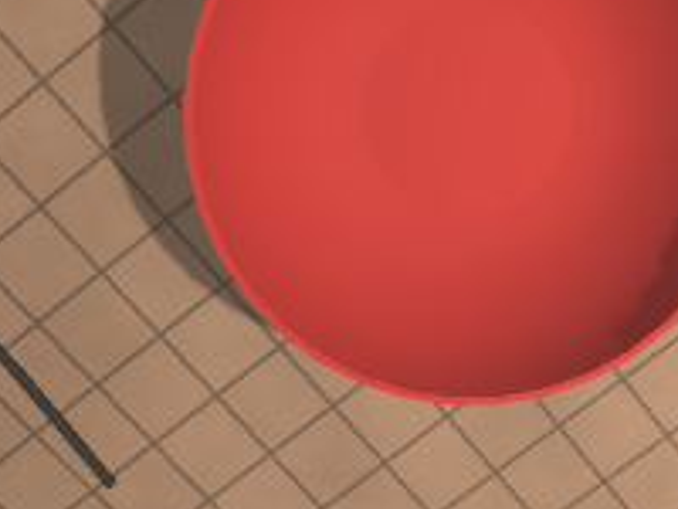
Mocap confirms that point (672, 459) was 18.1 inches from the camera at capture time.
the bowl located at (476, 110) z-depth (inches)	16.5
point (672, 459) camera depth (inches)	18.1
